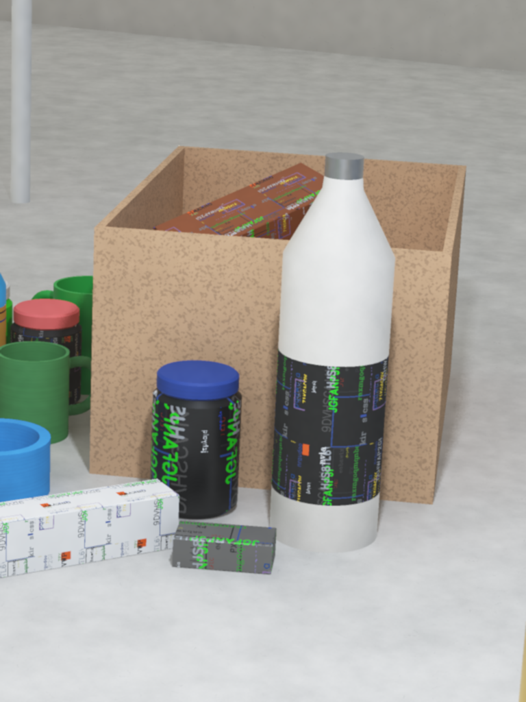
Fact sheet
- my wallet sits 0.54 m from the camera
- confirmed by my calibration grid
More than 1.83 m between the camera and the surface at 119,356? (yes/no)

no

